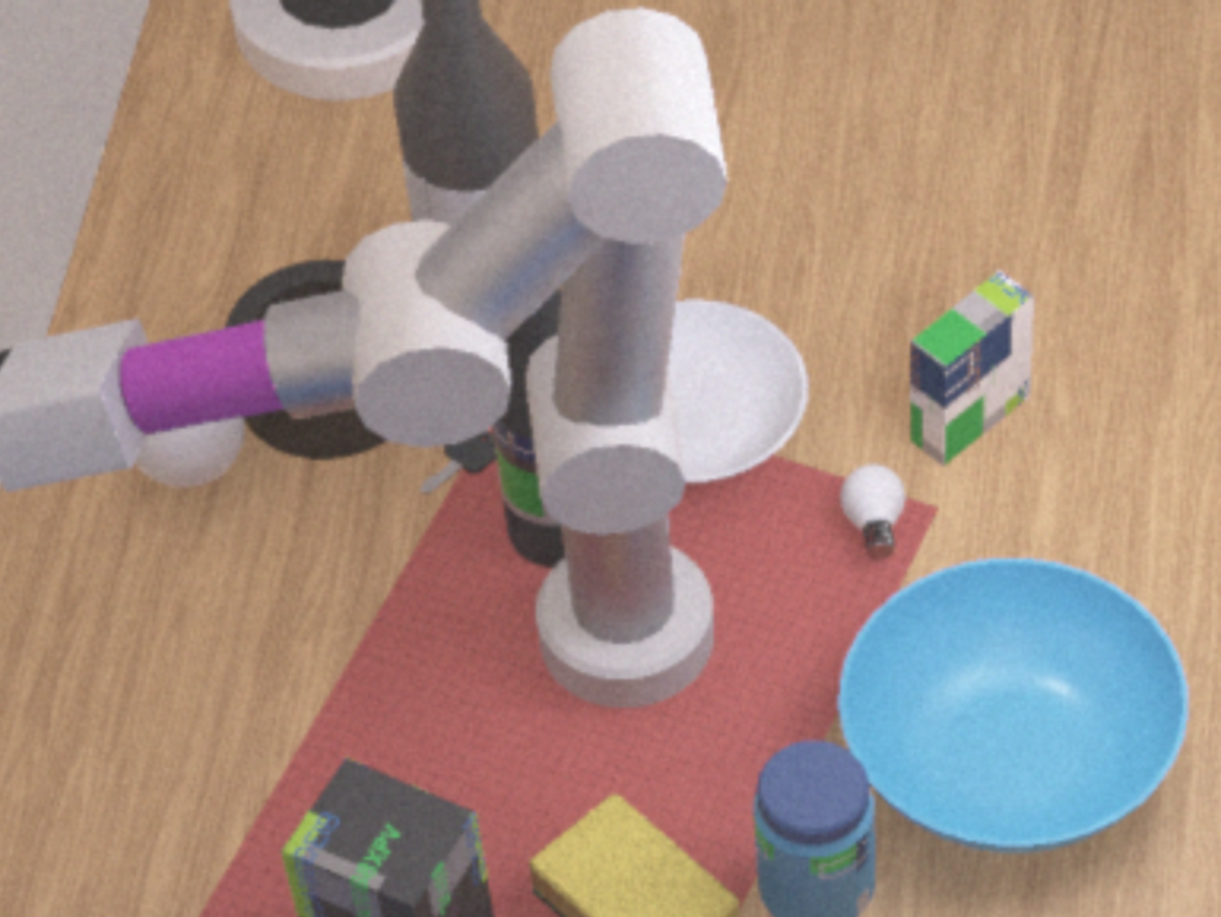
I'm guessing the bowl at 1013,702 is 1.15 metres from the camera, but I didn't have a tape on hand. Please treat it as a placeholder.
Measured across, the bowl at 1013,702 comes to 0.18 metres.
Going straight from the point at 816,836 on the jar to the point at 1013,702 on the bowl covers 0.2 metres.
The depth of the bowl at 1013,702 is 2.04 metres.
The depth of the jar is 1.88 metres.
